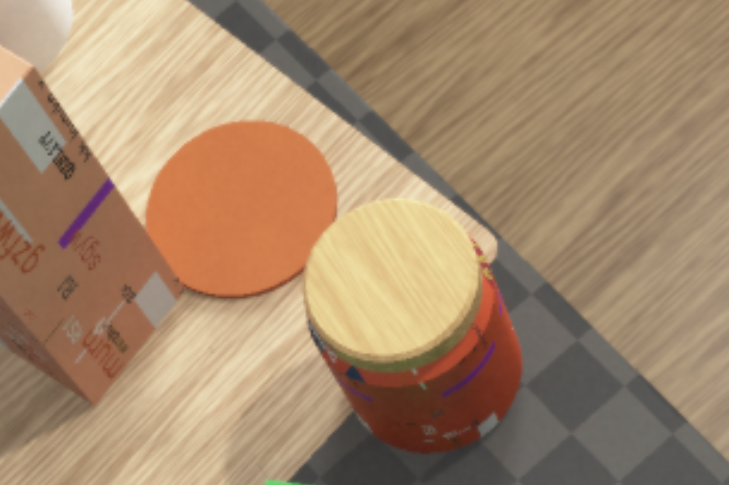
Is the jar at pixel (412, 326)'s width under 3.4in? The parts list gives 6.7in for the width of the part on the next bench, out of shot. yep
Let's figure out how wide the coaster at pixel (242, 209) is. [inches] approximately 3.2in
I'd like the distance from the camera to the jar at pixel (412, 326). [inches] approximately 35.9in
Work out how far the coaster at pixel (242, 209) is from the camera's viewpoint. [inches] approximately 41.4in
